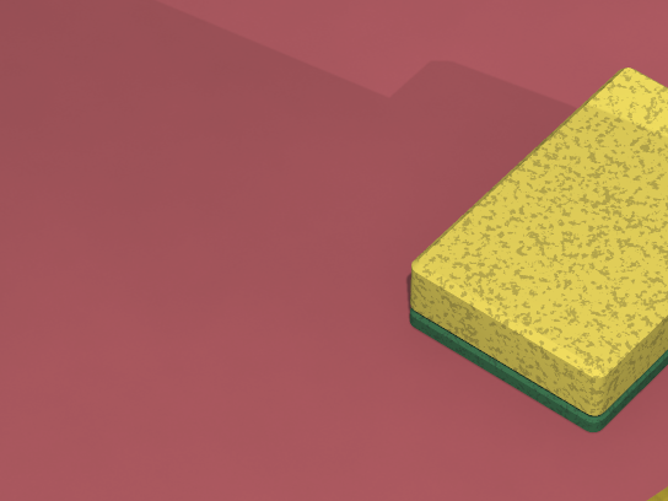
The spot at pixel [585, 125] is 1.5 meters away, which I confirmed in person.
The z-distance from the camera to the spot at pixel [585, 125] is 1.5 meters.
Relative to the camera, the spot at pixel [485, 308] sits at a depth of 1.45 meters.
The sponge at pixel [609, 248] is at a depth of 1.46 meters.
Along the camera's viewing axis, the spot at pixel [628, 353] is 1.44 meters out.
